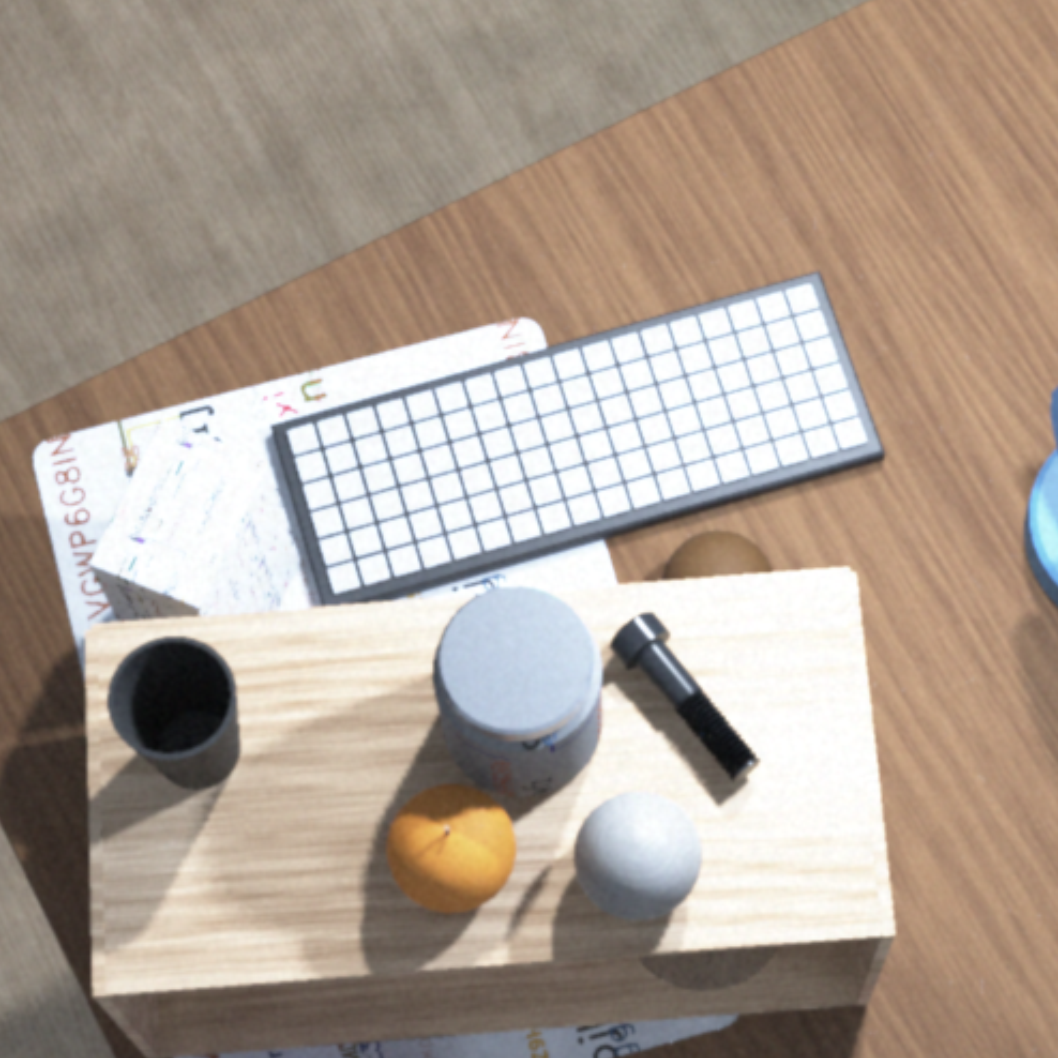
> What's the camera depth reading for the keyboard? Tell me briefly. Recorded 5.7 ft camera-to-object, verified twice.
5.7 ft.
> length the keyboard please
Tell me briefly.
1.2 ft end to end.
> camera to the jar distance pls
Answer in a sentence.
It's 4.6 ft away.
